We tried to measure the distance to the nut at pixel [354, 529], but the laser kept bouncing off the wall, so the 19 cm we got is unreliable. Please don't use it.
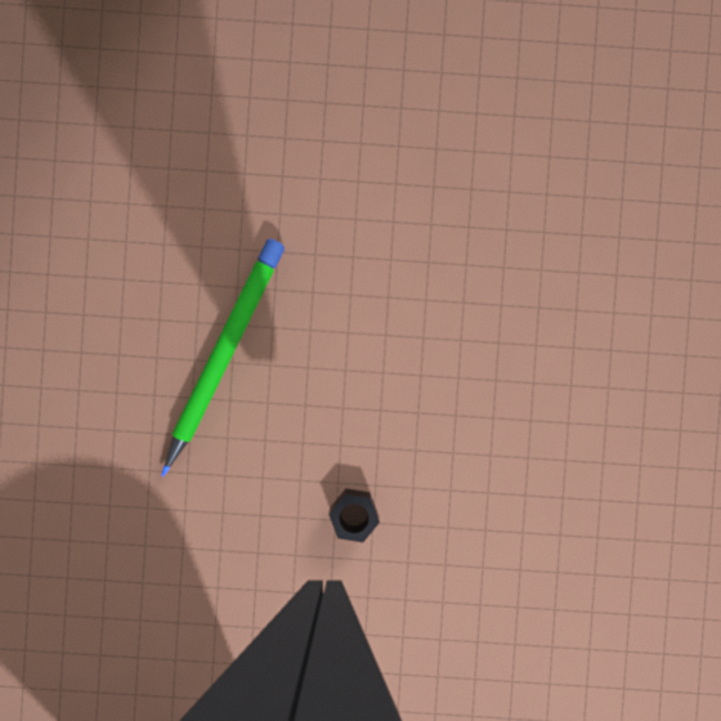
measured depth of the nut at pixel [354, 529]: 18.1 cm
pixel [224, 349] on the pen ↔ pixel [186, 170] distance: 6.8 cm
